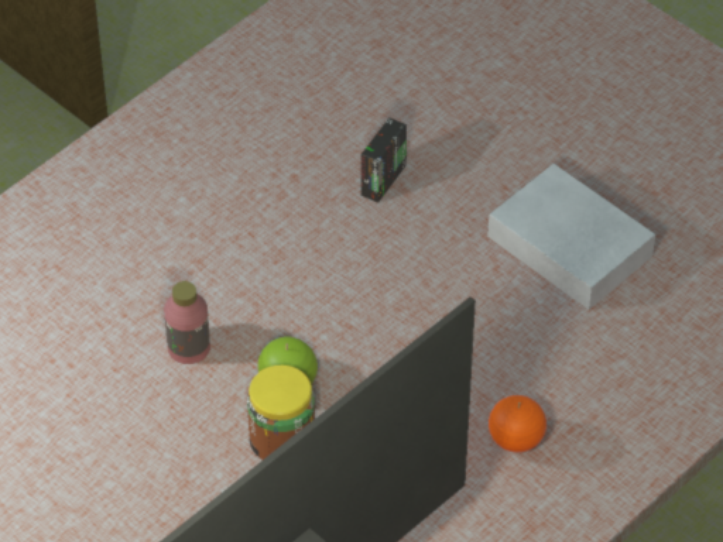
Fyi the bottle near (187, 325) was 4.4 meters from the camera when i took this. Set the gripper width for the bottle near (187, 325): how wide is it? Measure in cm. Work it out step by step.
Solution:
Depth ≈ 440.0 cm, as given
Endpoints: (165, 324), (208, 320)
Size in pixels = sqrt((208 - 165)^2 + (324 - 320)^2) = 43 px
Focal length ≈ 2630 px
Real size = depth * size in pixels / focal length = 440.0 * 43 / 2630 = 7.2 cm
